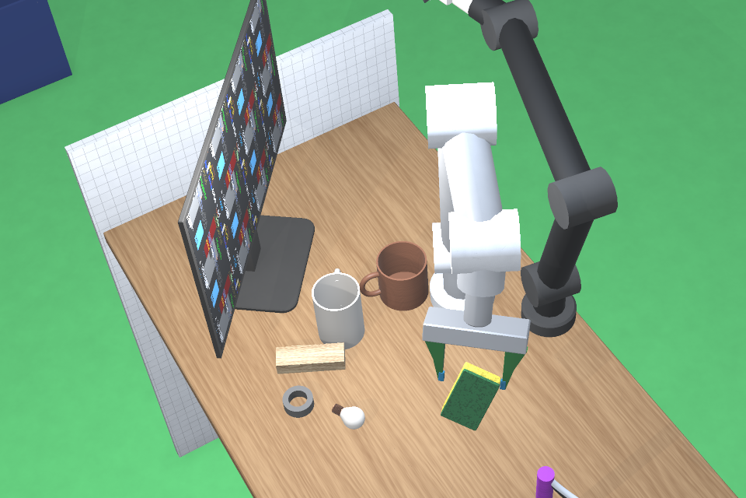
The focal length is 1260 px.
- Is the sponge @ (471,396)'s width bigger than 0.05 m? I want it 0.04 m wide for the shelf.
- yes
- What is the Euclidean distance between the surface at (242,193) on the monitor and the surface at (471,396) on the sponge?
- 0.55 m
